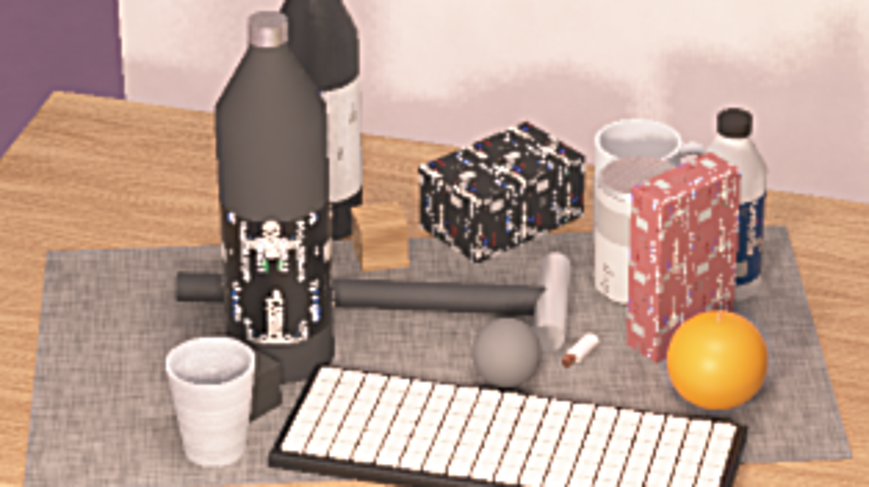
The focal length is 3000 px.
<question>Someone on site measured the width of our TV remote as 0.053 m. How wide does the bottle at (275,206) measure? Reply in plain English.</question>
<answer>The width across the bottle at (275,206) works out to 0.08 m.</answer>
